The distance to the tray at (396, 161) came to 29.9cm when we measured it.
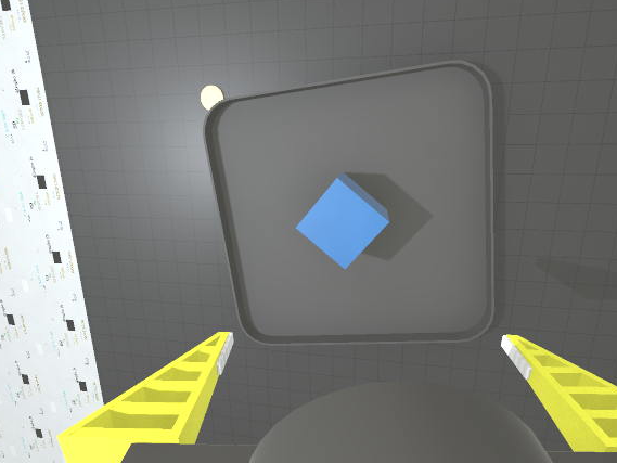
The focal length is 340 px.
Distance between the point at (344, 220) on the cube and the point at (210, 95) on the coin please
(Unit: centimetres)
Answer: about 17.6cm
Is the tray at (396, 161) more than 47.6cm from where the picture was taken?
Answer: no
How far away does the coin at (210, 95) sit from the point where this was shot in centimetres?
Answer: about 31.7cm
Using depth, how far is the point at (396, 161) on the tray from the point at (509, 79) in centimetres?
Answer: about 10.8cm
